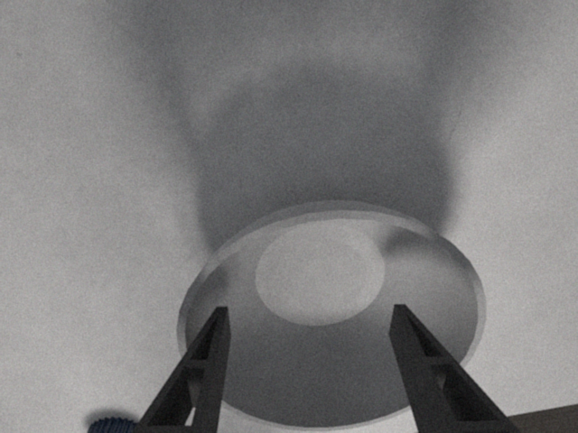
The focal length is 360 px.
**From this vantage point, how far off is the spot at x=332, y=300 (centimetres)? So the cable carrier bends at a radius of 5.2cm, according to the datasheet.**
17.6

